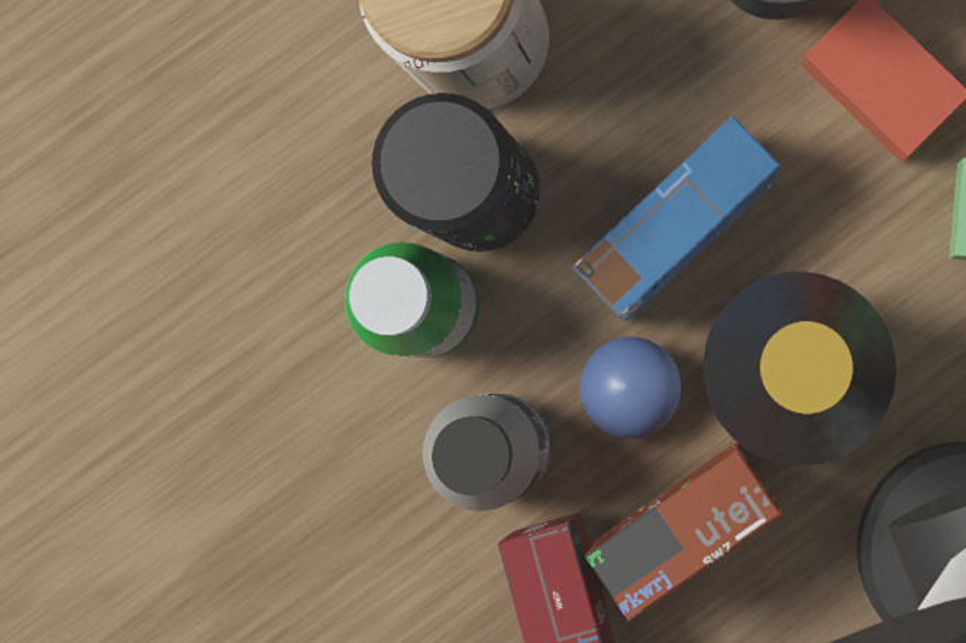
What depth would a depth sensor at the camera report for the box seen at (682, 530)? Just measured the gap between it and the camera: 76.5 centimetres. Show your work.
Distance from the camera = 76.5 cm (from the question)
There's nothing to calculate: the depth is 76.5 cm.
